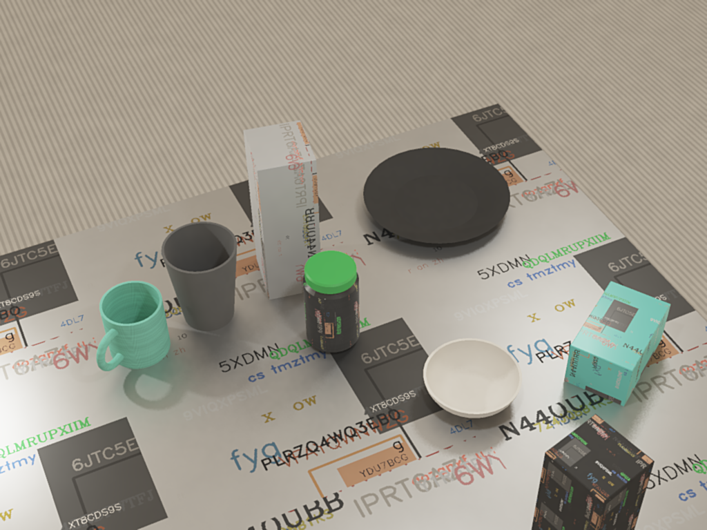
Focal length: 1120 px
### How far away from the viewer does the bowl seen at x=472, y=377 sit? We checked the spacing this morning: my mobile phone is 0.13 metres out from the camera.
1.31 metres or so.

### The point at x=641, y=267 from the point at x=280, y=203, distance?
Looks like 0.48 metres.

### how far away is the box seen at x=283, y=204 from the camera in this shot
It's 1.31 metres away.

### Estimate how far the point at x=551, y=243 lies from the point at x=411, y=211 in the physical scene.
About 0.19 metres, straight-line.

